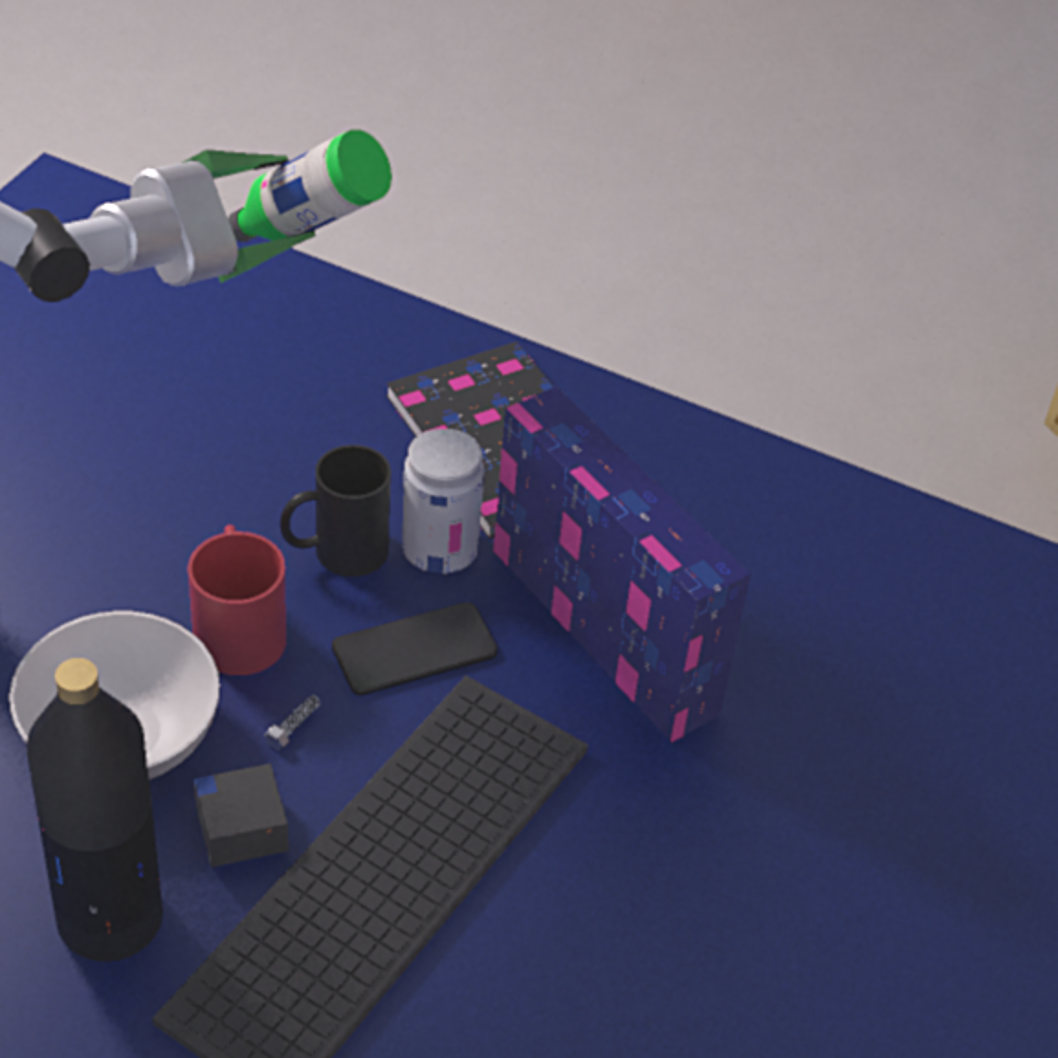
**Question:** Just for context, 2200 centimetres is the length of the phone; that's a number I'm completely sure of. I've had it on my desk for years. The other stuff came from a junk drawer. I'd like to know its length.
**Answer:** 2200 centimetres can't be right. It looks like about 14 centimetres.

